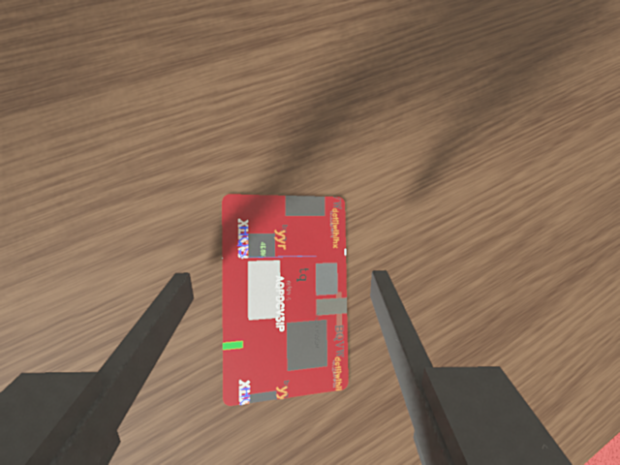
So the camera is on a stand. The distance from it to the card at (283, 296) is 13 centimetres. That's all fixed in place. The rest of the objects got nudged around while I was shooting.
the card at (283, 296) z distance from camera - 13 centimetres
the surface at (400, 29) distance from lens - 15 centimetres
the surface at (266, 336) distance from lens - 13 centimetres
